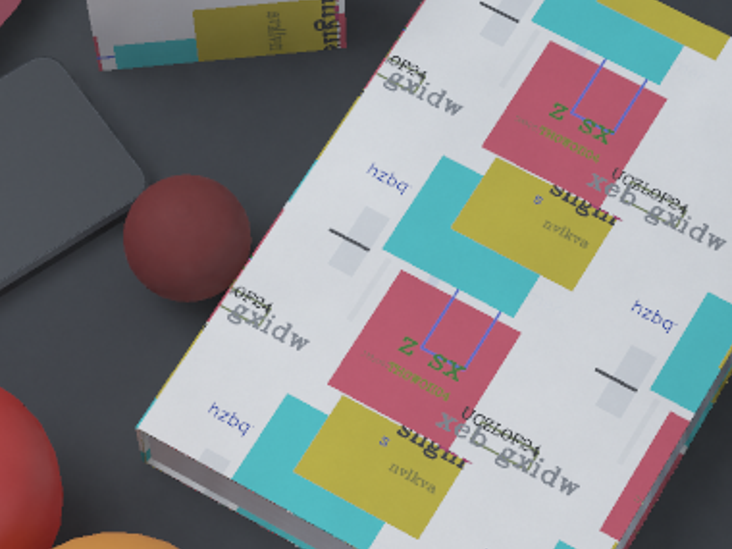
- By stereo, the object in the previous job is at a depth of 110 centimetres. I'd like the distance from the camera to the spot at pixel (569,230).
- around 106 centimetres
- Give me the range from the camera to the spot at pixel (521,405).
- around 103.2 centimetres
